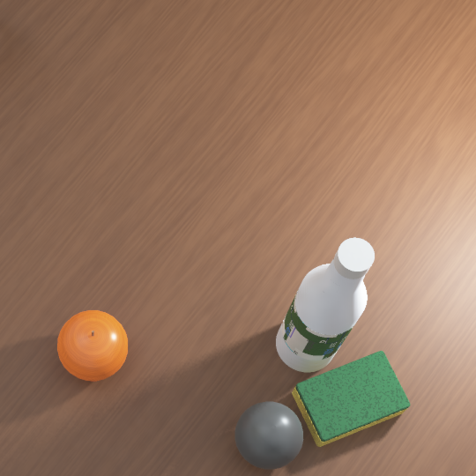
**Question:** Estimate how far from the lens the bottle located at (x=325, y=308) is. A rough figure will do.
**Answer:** 102 cm

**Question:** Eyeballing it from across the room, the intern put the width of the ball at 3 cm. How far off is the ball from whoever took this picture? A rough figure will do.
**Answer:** 108 cm

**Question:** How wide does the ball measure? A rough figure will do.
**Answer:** 6 cm

